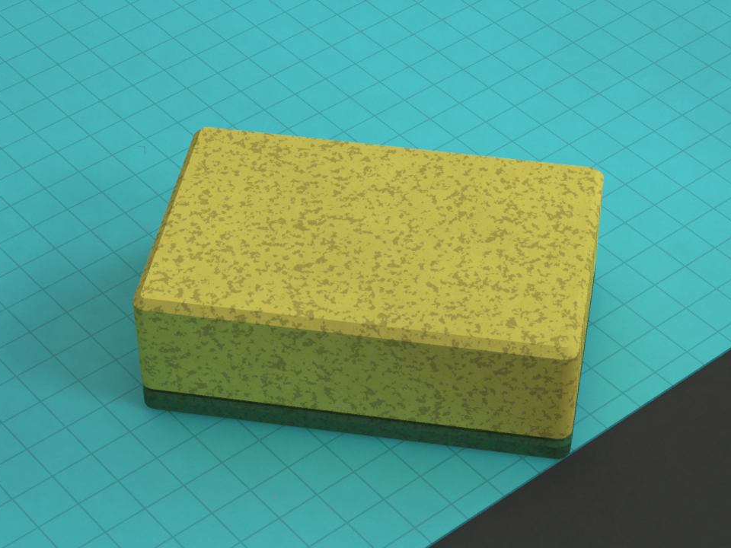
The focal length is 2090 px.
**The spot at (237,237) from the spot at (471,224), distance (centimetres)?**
5.6 cm

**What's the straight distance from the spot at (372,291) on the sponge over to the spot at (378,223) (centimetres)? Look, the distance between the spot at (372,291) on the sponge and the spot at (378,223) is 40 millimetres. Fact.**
4 cm

